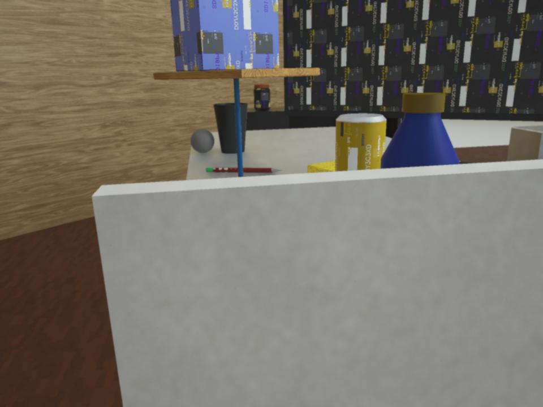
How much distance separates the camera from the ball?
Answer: Along the camera's viewing axis, the ball is 1.014 m out.
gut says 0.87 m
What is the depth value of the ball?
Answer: The scene depth at the ball is 1.014 m.
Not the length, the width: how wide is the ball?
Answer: The true width of the ball is 0.054 m.
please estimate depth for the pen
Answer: The camera sees the pen at a depth of 0.823 m.
